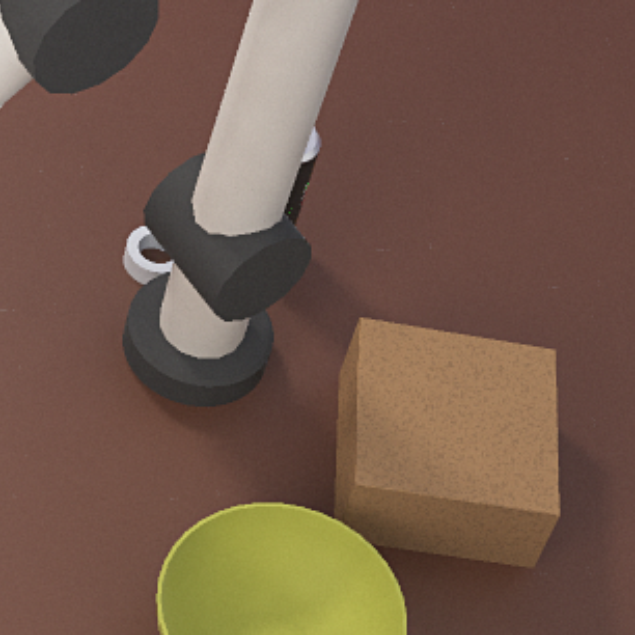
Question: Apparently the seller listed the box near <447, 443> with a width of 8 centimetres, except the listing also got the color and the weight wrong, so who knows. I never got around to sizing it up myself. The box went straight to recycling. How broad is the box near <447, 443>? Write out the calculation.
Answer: Depth ≈ 204.1 cm
Endpoints: (340, 427), (557, 459)
Size in pixels = √((557 - 340)² + (459 - 427)²) = 219 px
Focal length ≈ 2610 px
Real size = depth · size in pixels / focal length = 204.1 · 219 / 2610 = 17.1 cm
